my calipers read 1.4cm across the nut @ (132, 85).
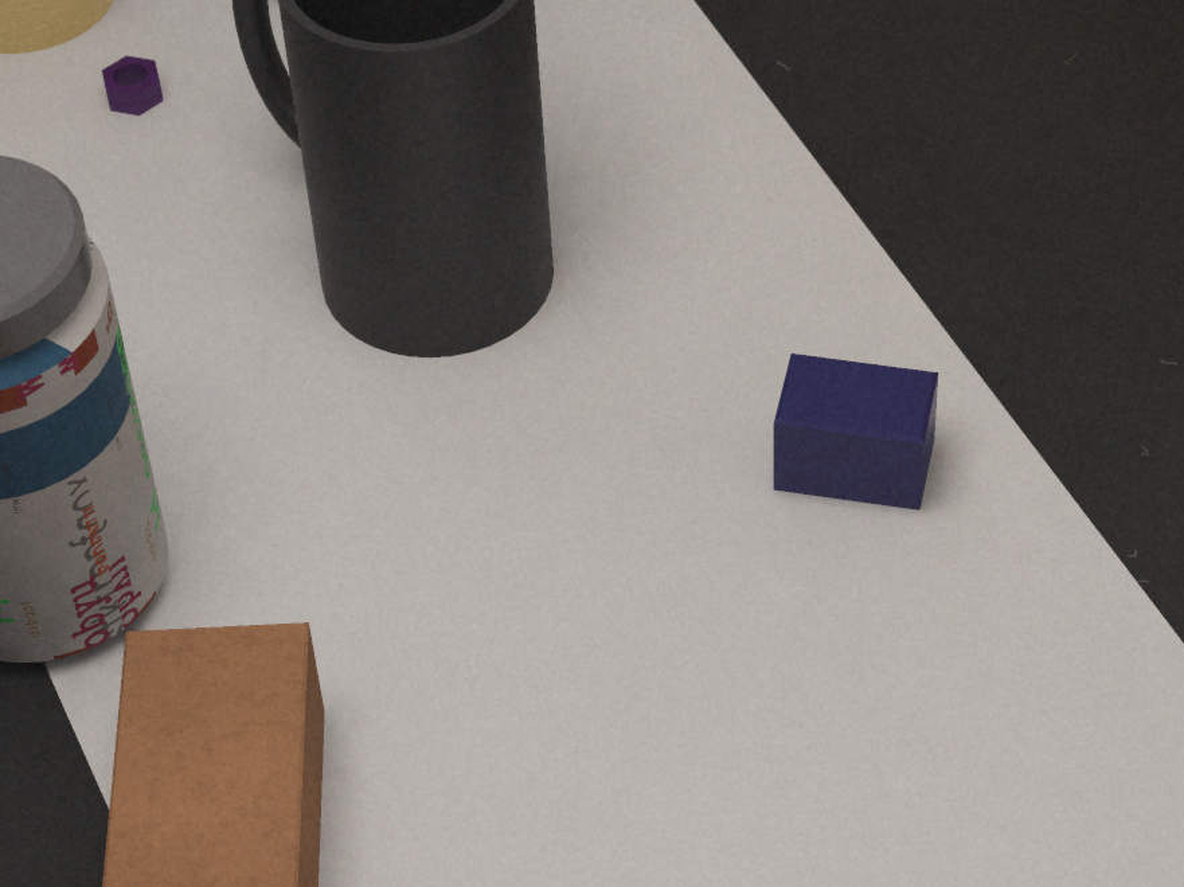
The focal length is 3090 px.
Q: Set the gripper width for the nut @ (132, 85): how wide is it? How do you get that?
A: Actual size: about 1.4 cm (your figure)
Answer: 1.4 cm
